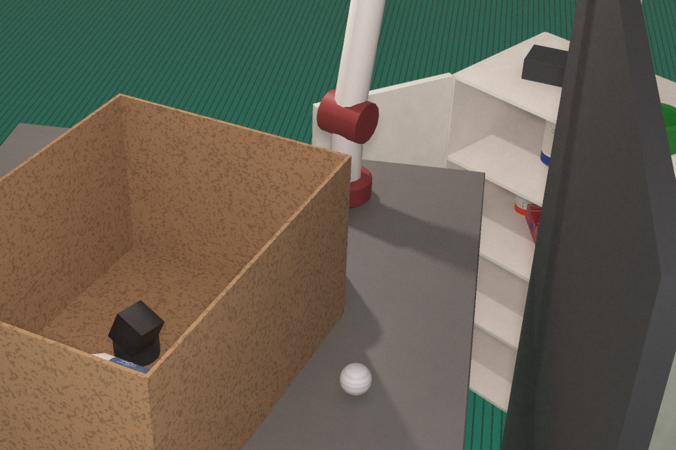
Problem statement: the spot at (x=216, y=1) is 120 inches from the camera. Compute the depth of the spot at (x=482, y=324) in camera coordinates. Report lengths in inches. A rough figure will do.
The distance from the camera to the spot at (x=482, y=324) is 67 inches.
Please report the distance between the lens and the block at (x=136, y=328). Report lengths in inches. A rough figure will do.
The block at (x=136, y=328) sits 35 inches from the camera.
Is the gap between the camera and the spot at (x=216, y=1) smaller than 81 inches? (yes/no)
No.
